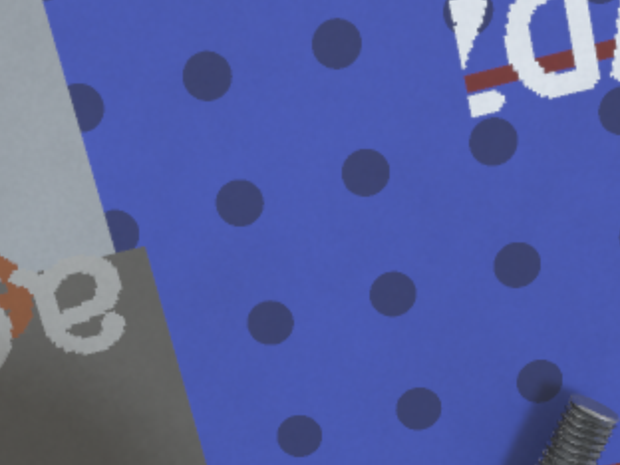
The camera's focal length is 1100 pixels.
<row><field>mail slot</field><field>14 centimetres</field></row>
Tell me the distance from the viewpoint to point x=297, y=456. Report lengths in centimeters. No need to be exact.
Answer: Point x=297, y=456 sits about 17 centimetres away.
